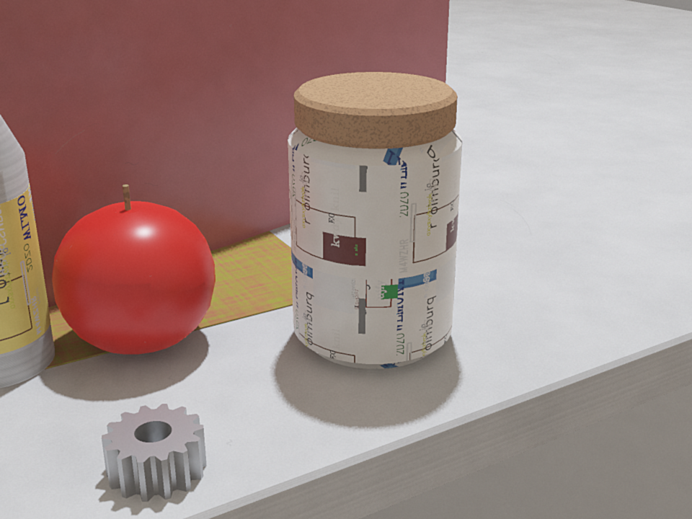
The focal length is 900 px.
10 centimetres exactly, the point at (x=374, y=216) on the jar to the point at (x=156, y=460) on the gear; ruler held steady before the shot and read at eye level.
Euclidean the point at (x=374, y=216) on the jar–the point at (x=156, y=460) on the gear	10 centimetres
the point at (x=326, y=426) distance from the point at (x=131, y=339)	7.3 centimetres
